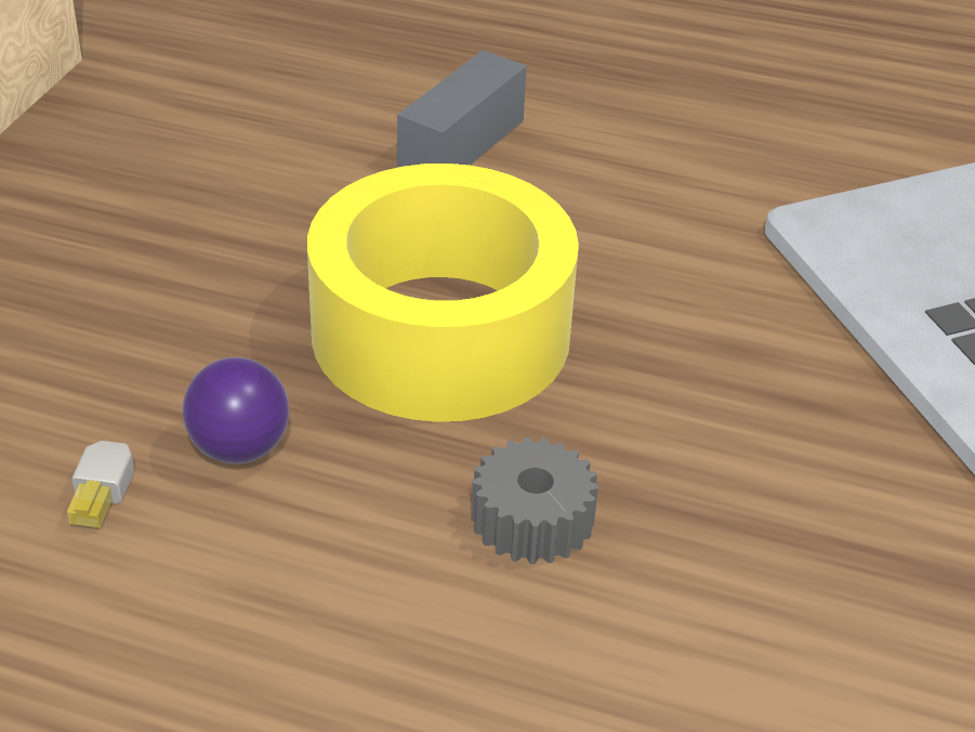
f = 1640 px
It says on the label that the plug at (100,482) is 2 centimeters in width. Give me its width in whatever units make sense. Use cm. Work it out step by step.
Real span: about 2.0 cm, as given
So the width is 2.0 cm.
